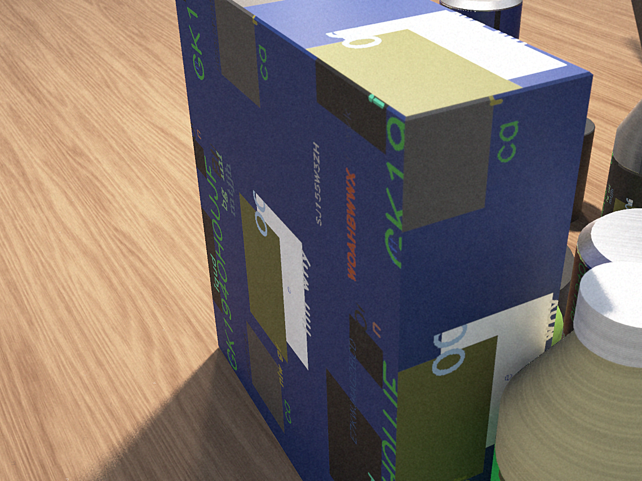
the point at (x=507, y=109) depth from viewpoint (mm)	212
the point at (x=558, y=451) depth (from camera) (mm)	226
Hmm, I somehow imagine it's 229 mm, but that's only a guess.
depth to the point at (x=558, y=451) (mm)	226
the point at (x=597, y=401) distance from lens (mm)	221
